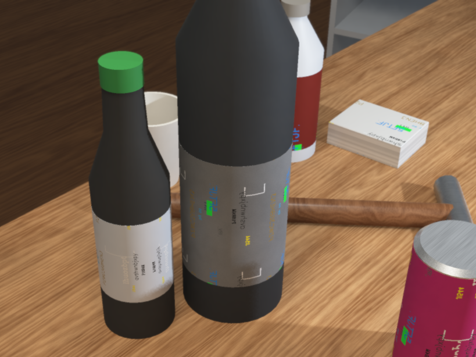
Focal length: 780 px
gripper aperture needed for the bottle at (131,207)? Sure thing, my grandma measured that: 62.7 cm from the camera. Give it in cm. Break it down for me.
Distance from the camera ~ 62.7 cm (your figure)
Edge pixels: (91, 199), (170, 190)
Span in pixels = sqrt((170 - 91)**2 + (199 - 190)**2) = 80 px
Physical span = distance from the camera * span in pixels / focal length = 62.7 * 80 / 780 = 6.4 cm
